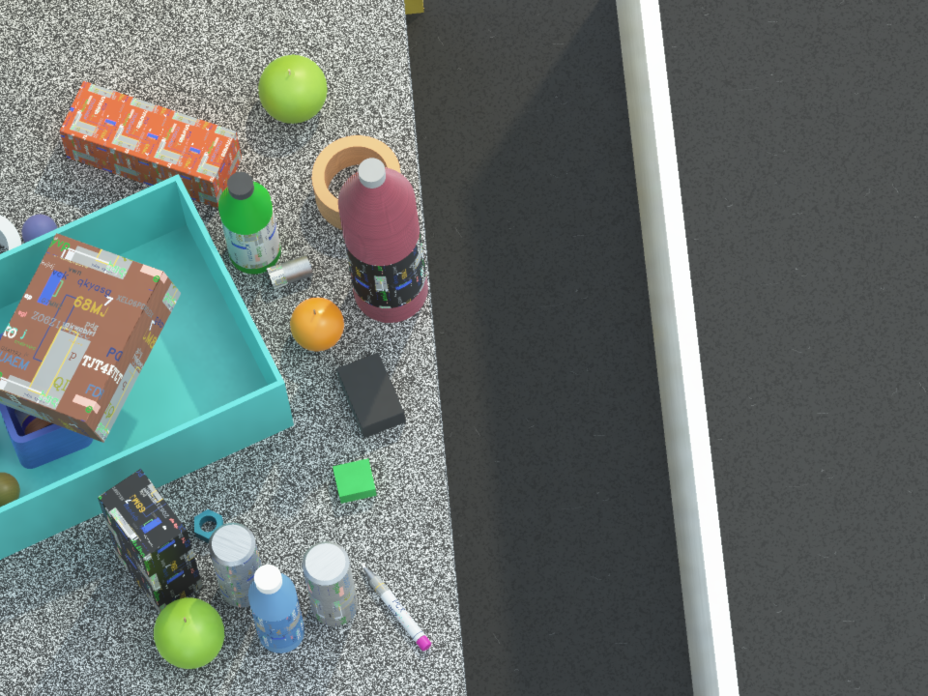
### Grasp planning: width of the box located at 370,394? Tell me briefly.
It's about 0.06 m across.

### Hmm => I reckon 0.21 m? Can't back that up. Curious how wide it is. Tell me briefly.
Roughly 0.06 m.

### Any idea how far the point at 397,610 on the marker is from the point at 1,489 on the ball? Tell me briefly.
Just about 0.48 m.

